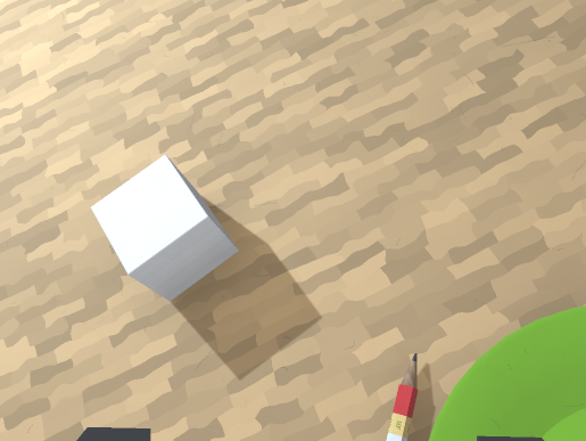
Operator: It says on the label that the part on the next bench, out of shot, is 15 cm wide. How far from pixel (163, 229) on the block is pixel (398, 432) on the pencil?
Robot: 16 cm.
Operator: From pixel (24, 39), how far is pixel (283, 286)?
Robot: 32.7 cm.
